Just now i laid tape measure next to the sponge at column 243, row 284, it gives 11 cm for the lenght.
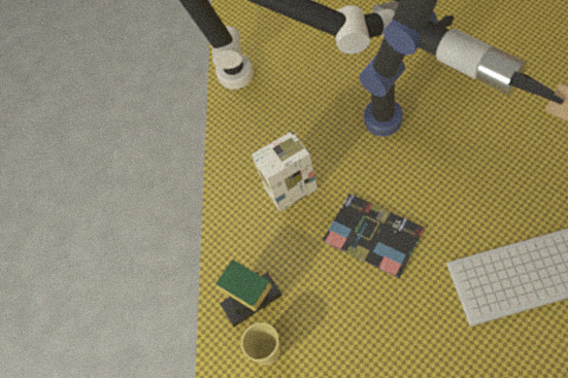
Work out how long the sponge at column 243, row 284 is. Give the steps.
Physical size ~ 11.0 cm (from the question)
No estimate is needed, so the answer is 11.0 cm.
